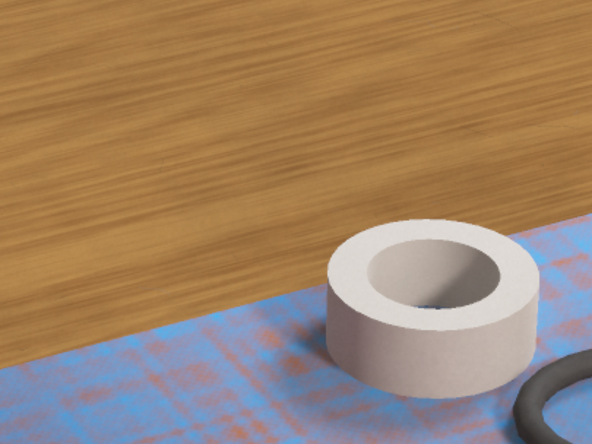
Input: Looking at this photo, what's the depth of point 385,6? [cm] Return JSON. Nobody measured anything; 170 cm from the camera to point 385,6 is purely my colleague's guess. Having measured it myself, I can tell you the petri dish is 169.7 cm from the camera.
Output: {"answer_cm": 242.5}
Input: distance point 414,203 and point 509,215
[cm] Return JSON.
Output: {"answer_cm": 5.4}
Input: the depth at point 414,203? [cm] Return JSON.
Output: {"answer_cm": 222.4}
